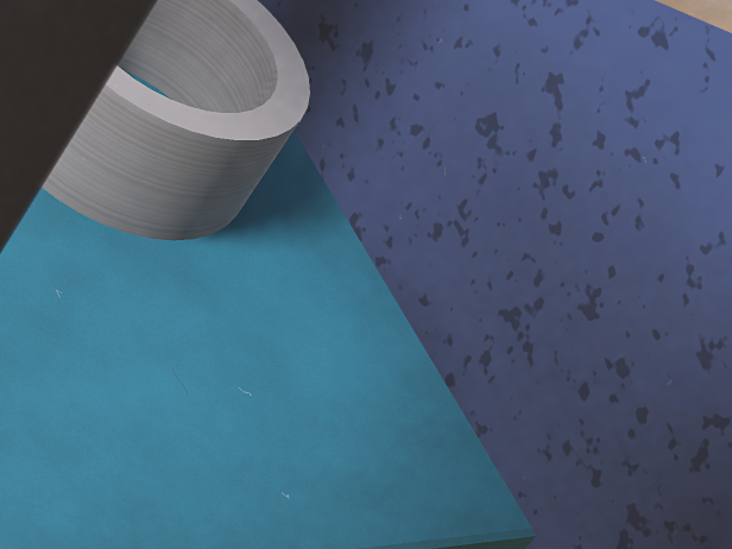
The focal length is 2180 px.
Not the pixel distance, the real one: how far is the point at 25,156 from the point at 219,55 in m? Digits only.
0.489
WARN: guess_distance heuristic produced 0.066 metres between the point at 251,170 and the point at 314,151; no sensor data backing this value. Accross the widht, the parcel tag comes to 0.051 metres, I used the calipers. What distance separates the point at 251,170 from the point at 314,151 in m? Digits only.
0.34
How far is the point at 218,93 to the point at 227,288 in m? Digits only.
0.084
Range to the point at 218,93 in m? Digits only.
0.775
